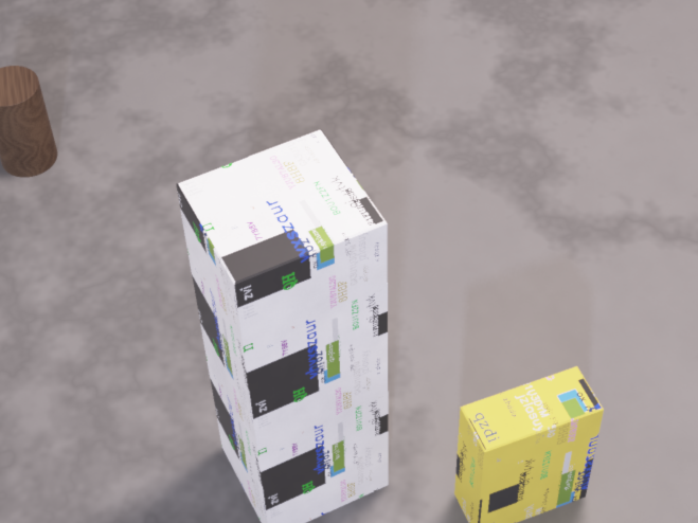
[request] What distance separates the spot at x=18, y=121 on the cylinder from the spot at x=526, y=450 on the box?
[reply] 405 mm
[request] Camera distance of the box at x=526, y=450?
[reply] 697 mm
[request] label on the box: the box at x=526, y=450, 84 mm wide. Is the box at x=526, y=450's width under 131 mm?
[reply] yes
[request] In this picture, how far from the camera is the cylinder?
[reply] 895 mm
